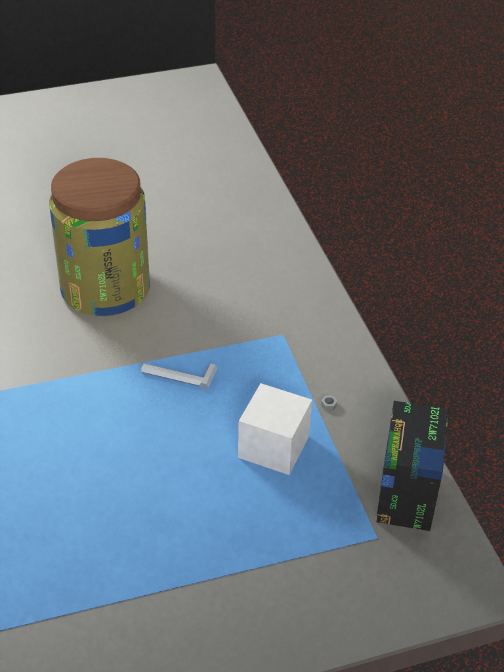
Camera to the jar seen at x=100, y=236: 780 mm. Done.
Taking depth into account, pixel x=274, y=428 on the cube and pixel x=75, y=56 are 1311 mm apart.
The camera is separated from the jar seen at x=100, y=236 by 780 mm.
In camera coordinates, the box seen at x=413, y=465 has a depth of 665 mm.
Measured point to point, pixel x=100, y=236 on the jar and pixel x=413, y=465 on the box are 272 mm apart.
